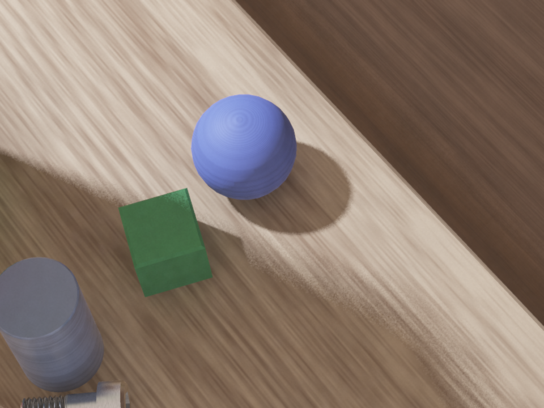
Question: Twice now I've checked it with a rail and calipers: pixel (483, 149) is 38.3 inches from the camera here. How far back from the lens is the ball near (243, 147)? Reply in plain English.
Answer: The distance from the camera to the ball near (243, 147) is 17.8 inches.

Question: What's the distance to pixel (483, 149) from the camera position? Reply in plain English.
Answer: The scene depth at pixel (483, 149) is 38.3 inches.

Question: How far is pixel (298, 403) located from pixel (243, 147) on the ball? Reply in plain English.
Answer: From pixel (243, 147) on the ball to pixel (298, 403) it is 3.1 inches.

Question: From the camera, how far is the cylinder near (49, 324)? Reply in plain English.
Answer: The distance from the camera to the cylinder near (49, 324) is 16.4 inches.

